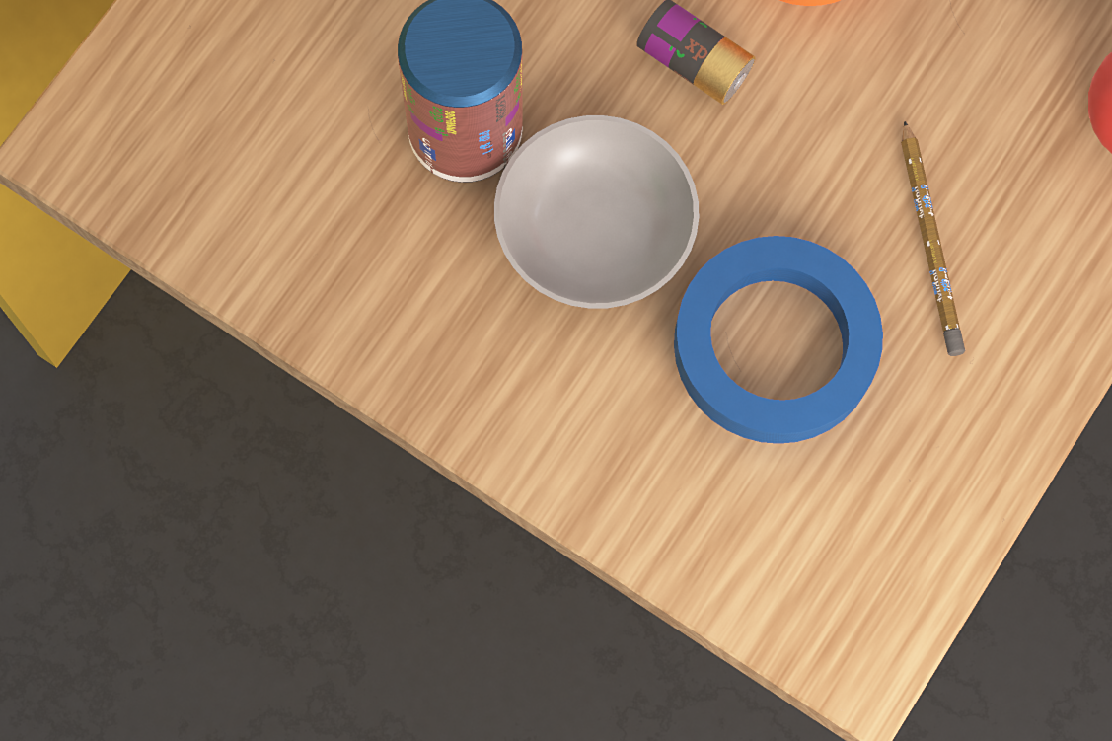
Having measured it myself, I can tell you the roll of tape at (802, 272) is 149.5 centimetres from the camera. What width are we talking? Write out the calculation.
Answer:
Distance = 149.5 cm, as given
Edge pixels: (678, 315), (878, 365)
Size in pixels = sqrt((878 - 678)**2 + (365 - 315)**2) = 206 px
Focal length ~ 2180 px
Actual size = distance * size in pixels / focal length = 149.5 * 206 / 2180 = 14.1 cm
